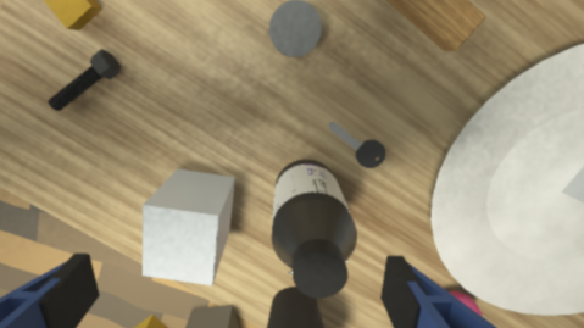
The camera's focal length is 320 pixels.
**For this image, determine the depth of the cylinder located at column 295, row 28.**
~20.5 cm

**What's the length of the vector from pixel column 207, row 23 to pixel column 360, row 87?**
~13 cm

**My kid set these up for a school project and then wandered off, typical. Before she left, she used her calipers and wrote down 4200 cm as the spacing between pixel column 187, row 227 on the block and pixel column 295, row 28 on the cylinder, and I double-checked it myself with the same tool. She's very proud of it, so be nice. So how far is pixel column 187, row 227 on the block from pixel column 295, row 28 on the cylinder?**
About 15 cm, going by the photo. Is 4200 cm a typo?

